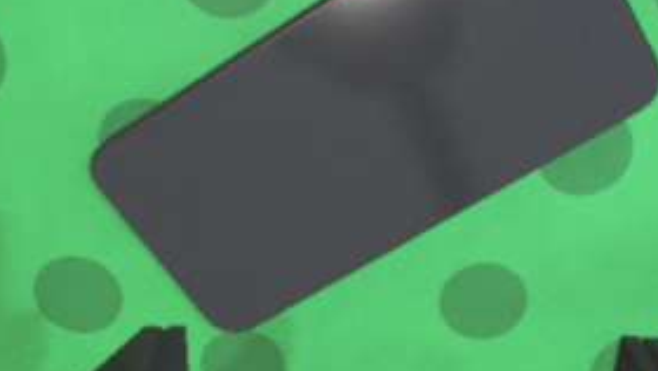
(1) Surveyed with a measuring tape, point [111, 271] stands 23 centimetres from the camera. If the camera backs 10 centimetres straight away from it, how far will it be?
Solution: 33 centimetres
